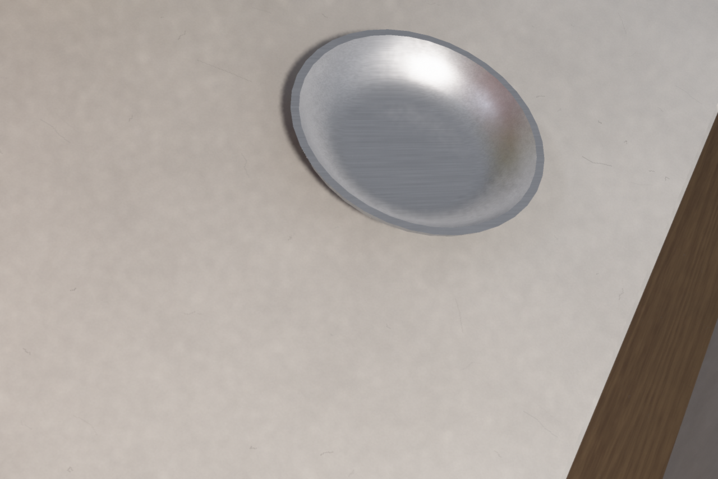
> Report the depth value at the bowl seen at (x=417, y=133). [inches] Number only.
15.9
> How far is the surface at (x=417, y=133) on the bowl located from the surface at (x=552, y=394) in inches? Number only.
4.3
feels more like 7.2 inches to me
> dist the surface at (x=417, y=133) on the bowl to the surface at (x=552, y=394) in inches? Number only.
4.3
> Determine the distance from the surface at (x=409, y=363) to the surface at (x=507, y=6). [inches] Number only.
7.5
